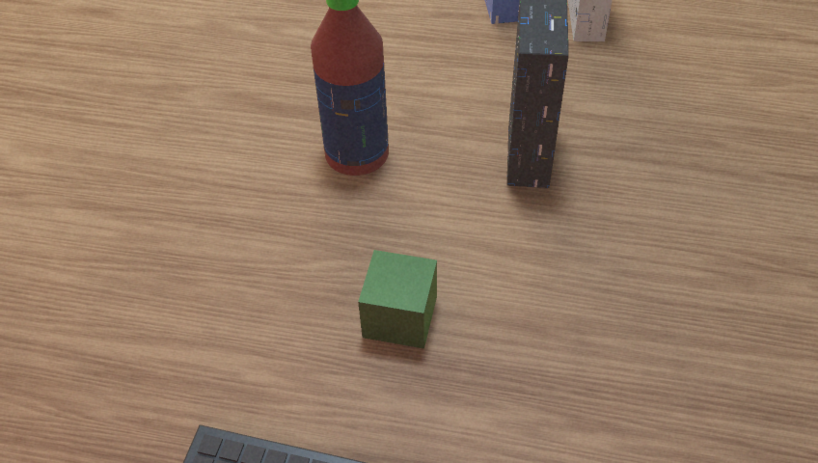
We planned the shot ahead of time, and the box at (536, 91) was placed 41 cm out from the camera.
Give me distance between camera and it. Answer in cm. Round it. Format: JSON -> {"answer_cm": 41}
